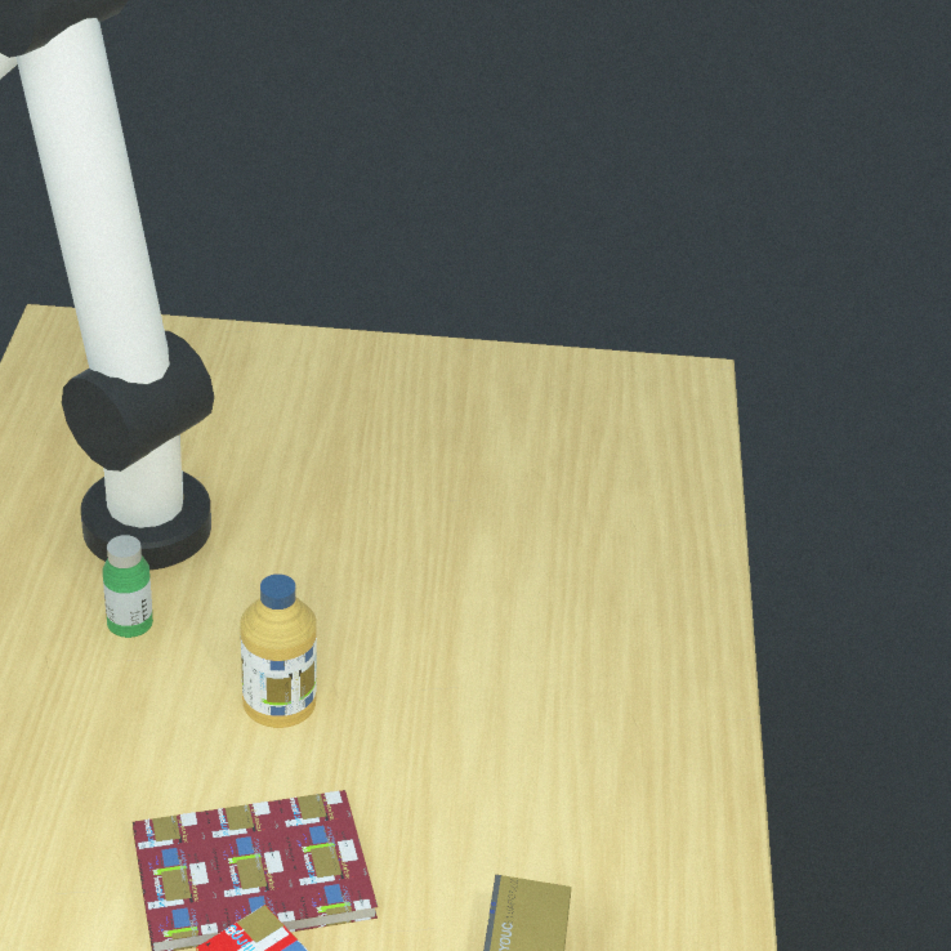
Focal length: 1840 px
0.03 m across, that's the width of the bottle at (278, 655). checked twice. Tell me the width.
0.03 m
